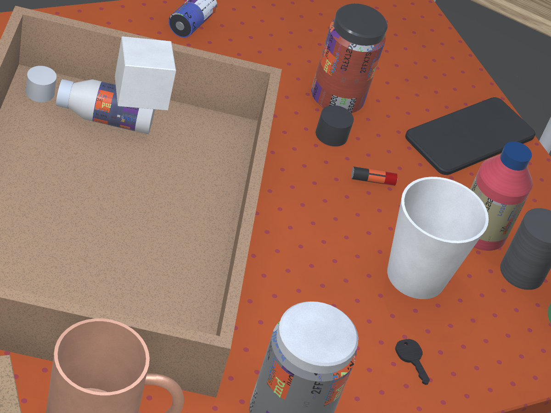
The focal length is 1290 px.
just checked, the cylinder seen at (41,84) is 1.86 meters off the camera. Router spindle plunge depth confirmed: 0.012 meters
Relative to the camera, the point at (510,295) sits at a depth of 1.81 meters.
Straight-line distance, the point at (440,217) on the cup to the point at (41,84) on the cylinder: 0.6 meters.
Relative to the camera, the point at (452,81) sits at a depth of 2.12 meters.
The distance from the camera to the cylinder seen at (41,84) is 1.86 meters.
